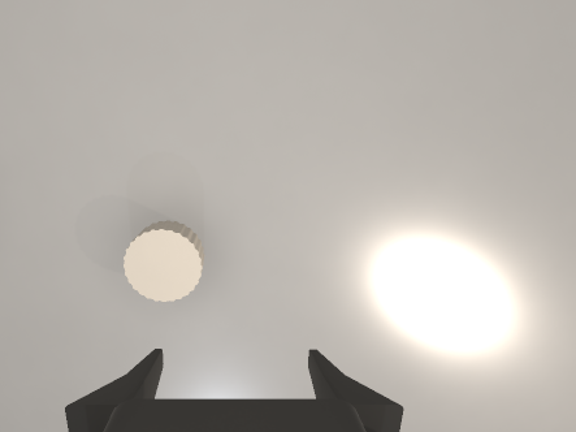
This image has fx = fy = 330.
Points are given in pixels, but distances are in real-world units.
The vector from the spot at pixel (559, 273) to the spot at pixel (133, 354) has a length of 39.5 cm.
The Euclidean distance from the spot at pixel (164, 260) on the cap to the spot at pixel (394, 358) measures 23.8 cm.
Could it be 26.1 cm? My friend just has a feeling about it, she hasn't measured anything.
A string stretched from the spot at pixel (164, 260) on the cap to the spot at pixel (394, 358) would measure 23.8 cm.
